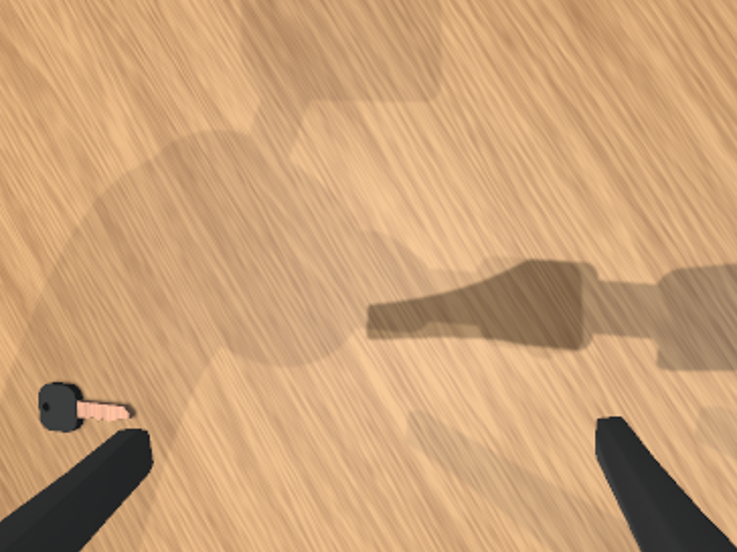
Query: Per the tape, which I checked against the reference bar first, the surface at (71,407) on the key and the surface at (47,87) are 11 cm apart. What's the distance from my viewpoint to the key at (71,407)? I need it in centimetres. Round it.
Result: The camera depth at the key at (71,407) is 21 cm.
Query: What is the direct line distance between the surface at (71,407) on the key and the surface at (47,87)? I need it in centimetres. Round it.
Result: Going straight from the surface at (71,407) on the key to the surface at (47,87) covers 11 cm.
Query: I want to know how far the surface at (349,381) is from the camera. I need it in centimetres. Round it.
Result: Relative to the camera, the surface at (349,381) sits at a depth of 17 cm.
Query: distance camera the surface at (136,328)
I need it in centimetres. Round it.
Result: The surface at (136,328) is at a depth of 20 cm.
